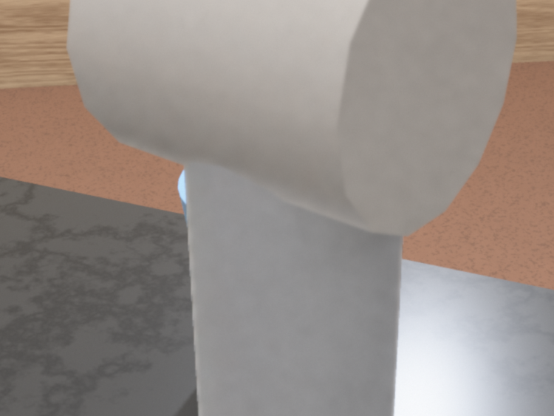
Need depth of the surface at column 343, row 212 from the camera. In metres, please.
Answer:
0.206 m
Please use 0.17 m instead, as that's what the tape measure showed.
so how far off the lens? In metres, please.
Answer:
0.17 m
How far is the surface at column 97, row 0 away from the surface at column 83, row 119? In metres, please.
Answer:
2.298 m
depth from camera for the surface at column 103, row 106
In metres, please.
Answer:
0.192 m
